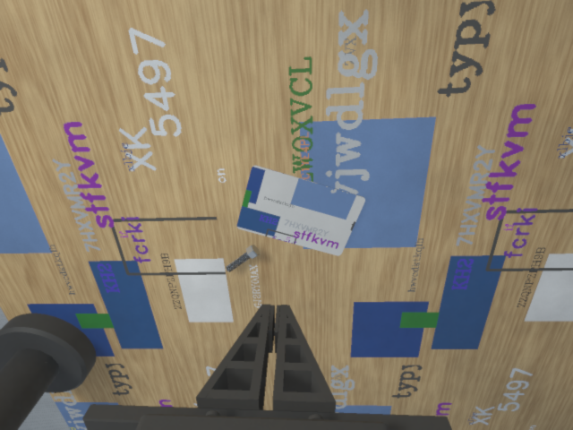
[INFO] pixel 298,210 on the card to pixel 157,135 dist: 11 centimeters
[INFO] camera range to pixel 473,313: 29 centimeters
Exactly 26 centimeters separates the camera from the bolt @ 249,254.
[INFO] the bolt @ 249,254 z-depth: 26 centimeters
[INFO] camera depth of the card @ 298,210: 25 centimeters
